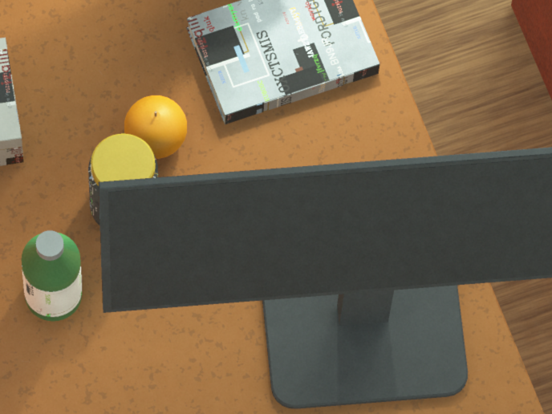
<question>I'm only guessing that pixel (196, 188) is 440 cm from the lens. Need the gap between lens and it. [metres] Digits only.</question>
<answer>3.56</answer>
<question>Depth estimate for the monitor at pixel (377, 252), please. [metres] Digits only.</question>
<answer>3.78</answer>
